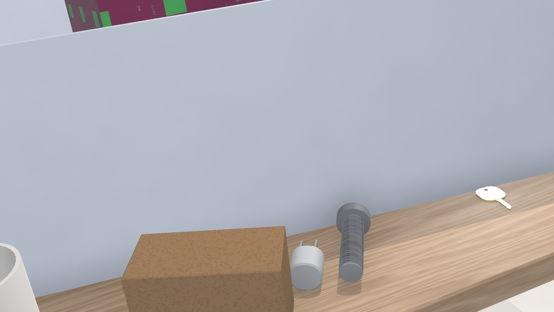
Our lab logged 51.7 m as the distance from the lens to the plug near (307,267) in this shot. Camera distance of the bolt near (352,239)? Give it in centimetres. 54.2 centimetres.
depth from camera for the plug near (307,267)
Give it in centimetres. About 51.7 centimetres, going by the photo. Is 51.7 m a typo?
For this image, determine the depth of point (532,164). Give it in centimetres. 64.8 centimetres.
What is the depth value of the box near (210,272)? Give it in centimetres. 44.2 centimetres.
